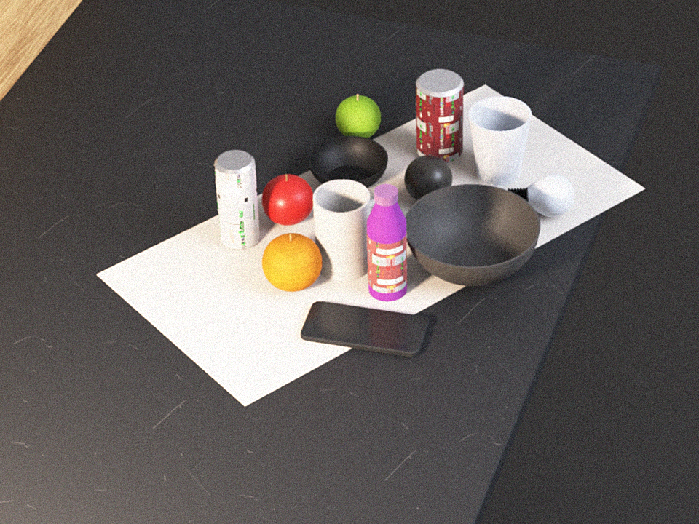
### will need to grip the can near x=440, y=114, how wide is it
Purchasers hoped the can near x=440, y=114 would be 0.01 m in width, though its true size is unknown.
0.06 m.

